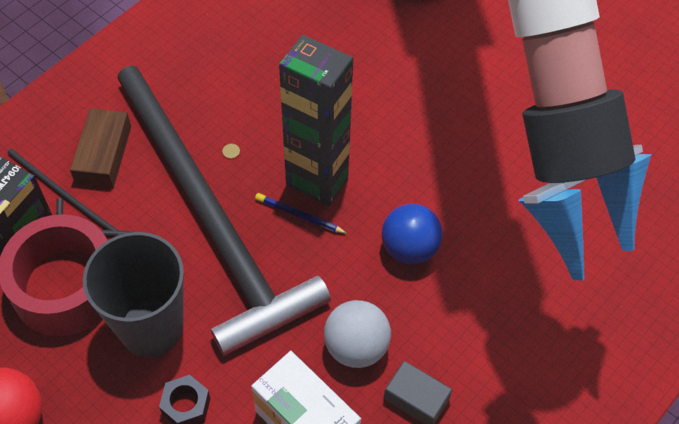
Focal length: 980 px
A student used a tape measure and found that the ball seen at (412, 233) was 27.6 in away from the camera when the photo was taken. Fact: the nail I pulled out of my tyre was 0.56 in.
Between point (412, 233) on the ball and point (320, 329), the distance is 3.8 in.
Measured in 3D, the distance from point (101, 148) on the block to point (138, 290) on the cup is 5.1 in.
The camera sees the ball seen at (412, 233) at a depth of 27.6 in.
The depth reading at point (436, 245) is 28 in.
